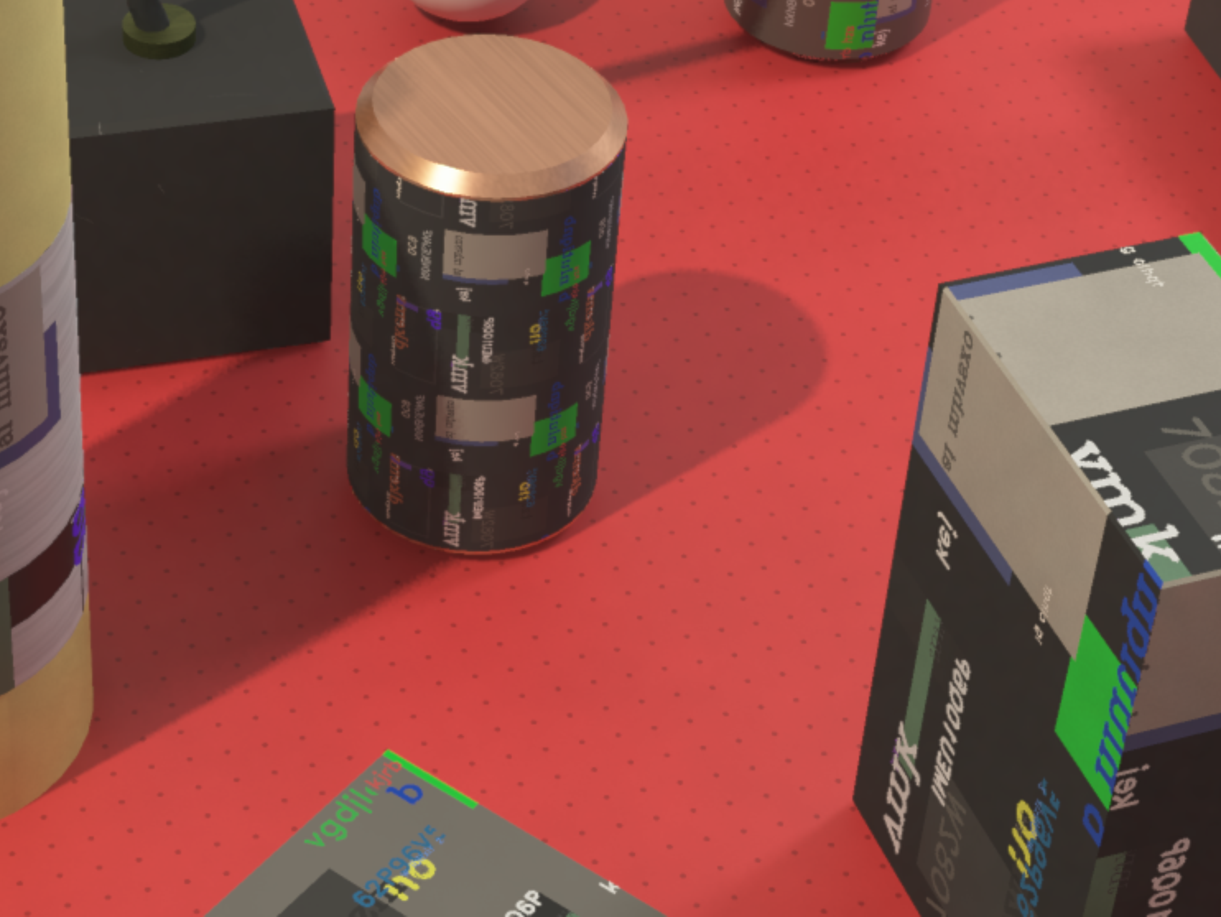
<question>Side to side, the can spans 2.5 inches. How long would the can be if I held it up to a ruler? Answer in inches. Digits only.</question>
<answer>5.2</answer>
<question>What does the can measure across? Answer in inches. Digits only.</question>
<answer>2.5</answer>
